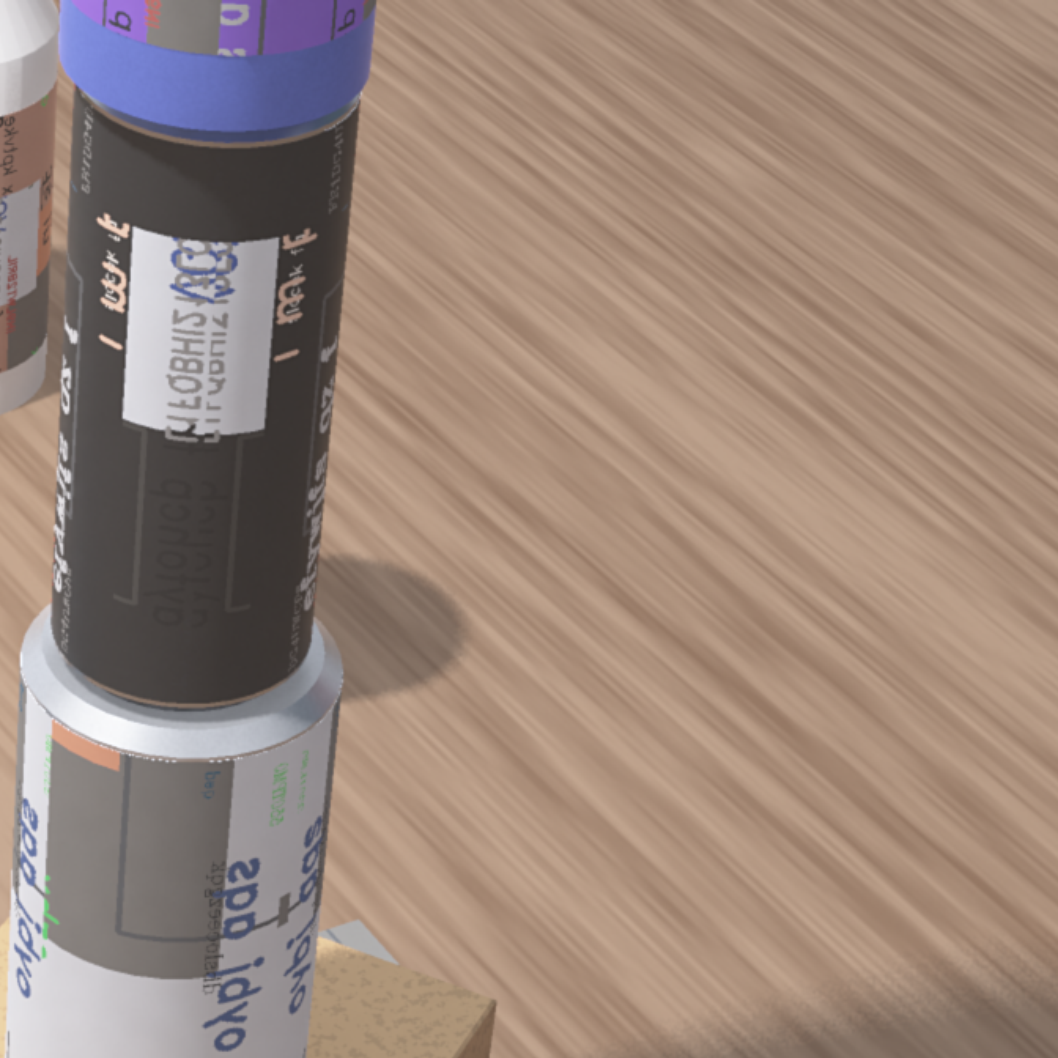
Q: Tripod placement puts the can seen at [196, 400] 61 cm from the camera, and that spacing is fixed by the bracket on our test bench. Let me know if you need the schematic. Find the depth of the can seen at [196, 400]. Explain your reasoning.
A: Depth = 61.0 cm (your figure)
Answer: 61.0 cm
